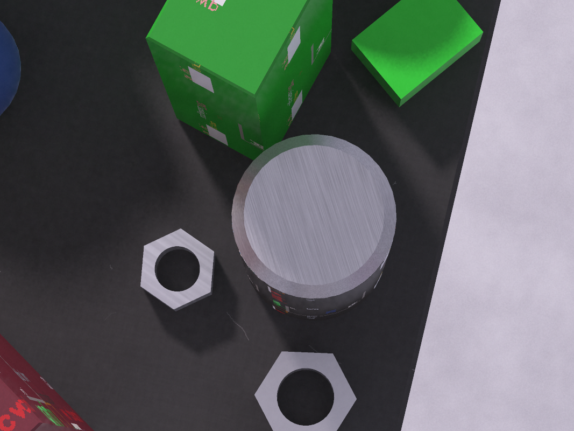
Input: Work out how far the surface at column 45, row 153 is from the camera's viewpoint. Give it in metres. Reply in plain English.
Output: Seen from the camera, the surface at column 45, row 153 lies at a depth of 1.001 metres.
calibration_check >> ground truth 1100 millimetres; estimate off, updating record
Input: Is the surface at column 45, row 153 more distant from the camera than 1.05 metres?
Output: yes
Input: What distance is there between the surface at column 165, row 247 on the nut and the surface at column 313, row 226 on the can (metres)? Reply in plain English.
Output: The straight-line distance between the surface at column 165, row 247 on the nut and the surface at column 313, row 226 on the can is 0.145 metres.
